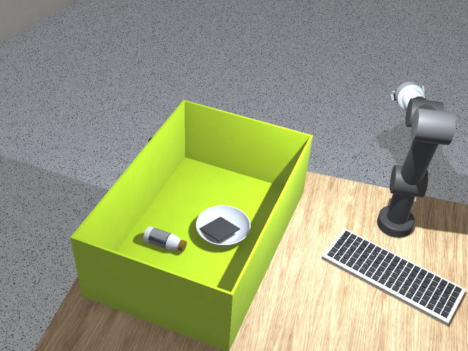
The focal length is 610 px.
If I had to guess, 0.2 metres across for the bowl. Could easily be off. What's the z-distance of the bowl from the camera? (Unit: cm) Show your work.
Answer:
True span ~ 15.1 cm
Opposite edges: (196, 225), (250, 225)
Span in pixels = 250 - 196 = 54 px
Depth = focal length * true span / span in pixels = 610 * 15.1 / 54 = 170.6 cm
